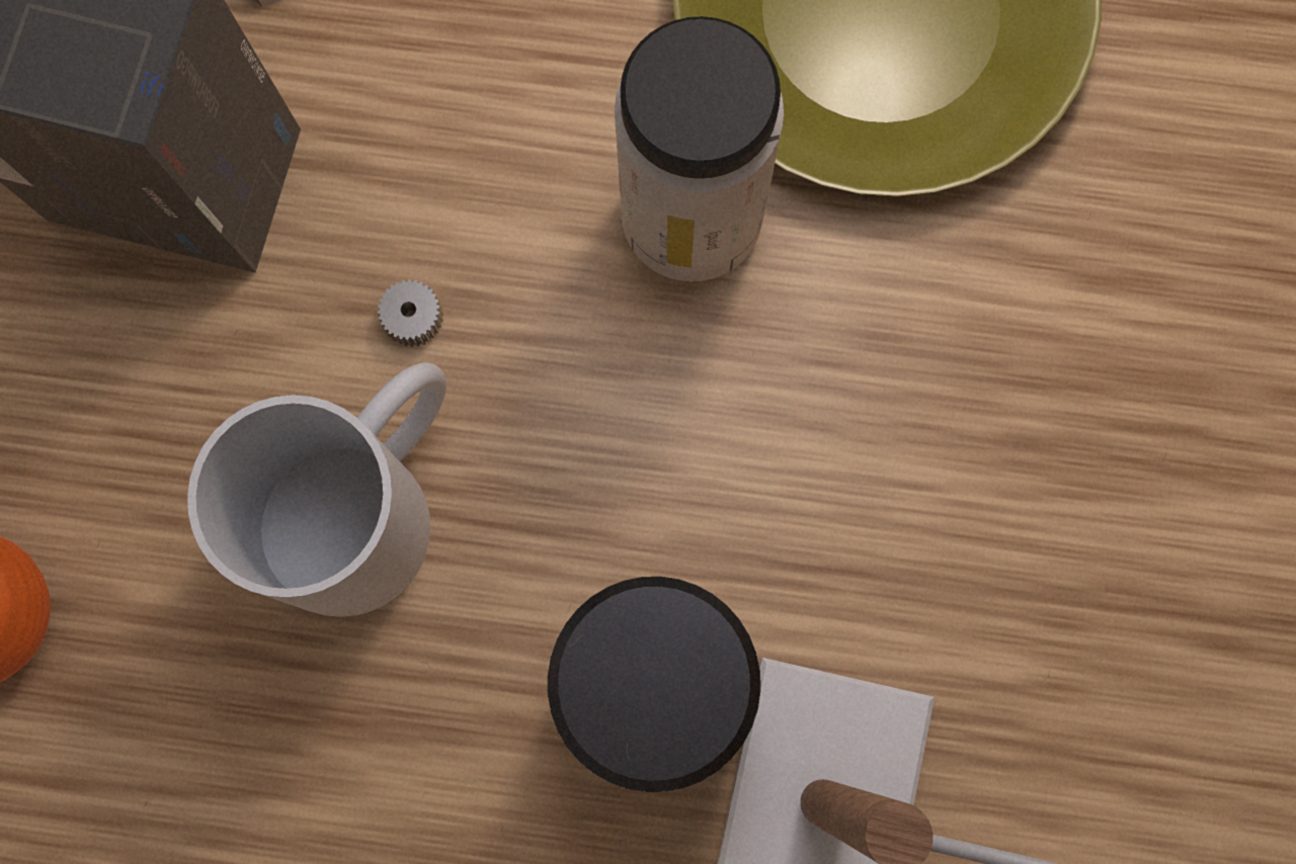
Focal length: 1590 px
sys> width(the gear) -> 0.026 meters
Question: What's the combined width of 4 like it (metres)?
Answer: 0.104 meters

